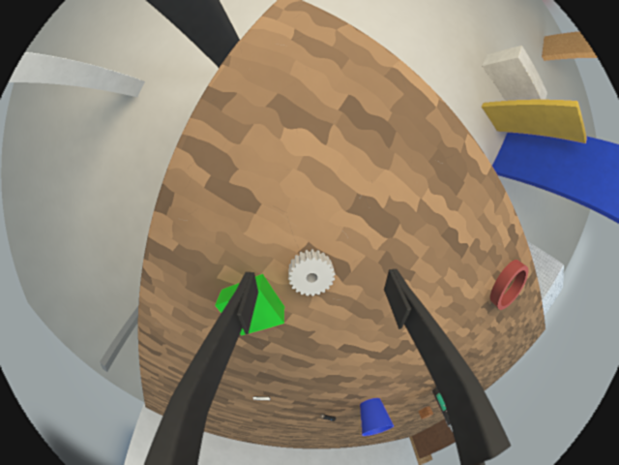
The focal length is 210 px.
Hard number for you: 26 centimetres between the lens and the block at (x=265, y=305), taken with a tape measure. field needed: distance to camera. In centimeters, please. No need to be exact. 26 centimetres
